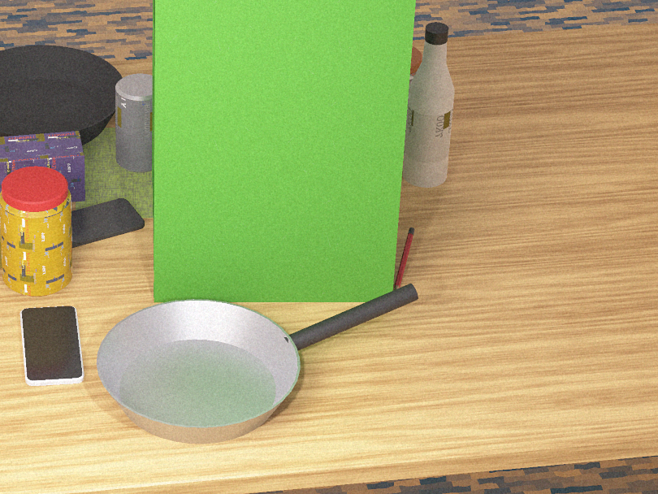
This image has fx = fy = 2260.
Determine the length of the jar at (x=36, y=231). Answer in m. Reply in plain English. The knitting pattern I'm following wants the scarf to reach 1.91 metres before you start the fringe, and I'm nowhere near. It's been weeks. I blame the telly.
Roughly 0.16 metres.
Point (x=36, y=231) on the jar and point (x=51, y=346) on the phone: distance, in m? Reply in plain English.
Just about 0.14 metres.
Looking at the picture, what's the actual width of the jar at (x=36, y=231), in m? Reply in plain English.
Probably around 0.09 metres.
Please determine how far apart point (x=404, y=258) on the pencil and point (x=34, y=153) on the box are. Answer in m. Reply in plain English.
Just about 0.5 metres.
